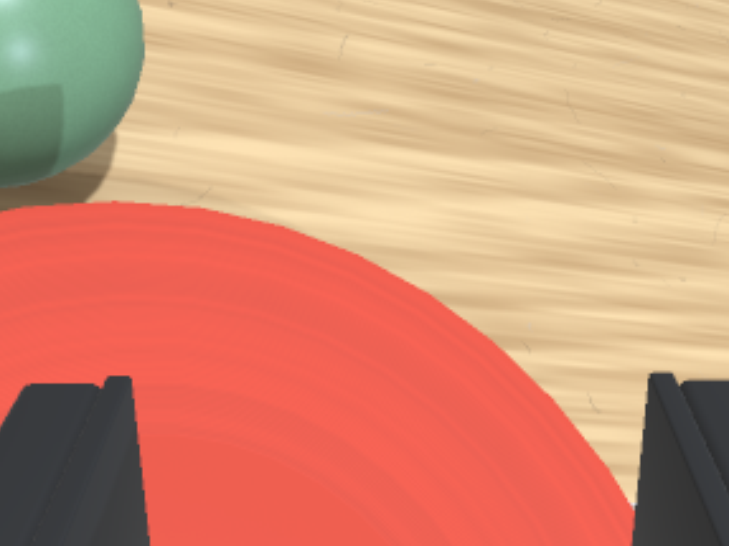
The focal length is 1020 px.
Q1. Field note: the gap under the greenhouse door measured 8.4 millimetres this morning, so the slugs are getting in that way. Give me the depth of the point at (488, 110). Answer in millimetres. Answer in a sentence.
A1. It's roughly 326 millimetres from the lens.

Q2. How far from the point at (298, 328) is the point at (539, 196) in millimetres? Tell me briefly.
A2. roughly 107 millimetres

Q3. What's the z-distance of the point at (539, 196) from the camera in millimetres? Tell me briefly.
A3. Maybe 314 millimetres.

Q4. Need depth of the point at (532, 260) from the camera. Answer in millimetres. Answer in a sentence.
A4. I'd estimate 299 millimetres.

